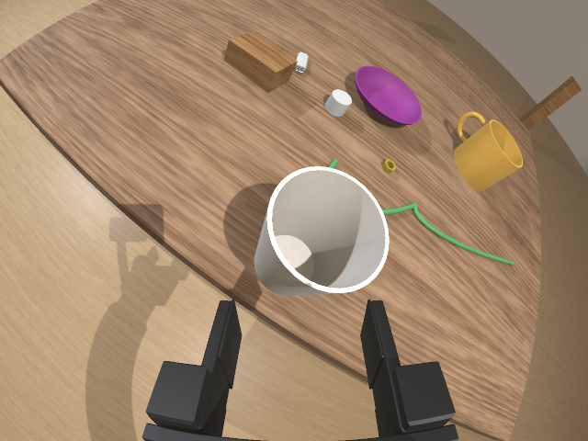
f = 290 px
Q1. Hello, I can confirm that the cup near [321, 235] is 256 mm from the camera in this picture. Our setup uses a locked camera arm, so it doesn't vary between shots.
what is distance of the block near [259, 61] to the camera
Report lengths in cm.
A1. 31.3 cm

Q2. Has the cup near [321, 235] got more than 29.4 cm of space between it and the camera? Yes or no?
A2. no

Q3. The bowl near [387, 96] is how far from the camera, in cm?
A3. 42.4 cm

